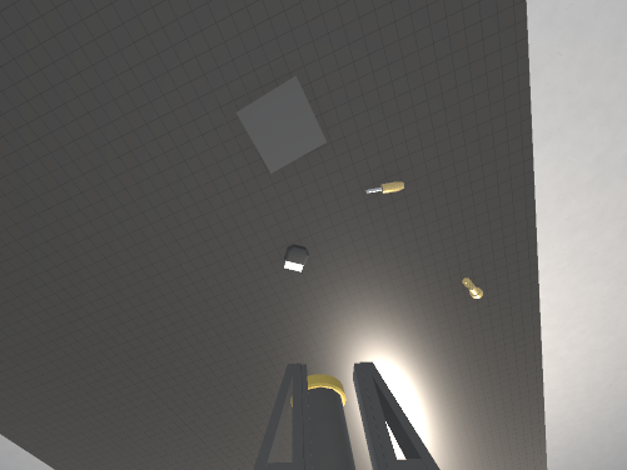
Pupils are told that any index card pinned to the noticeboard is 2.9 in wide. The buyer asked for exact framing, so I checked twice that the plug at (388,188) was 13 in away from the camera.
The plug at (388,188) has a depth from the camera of 13 in.
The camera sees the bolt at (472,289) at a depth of 15.5 in.
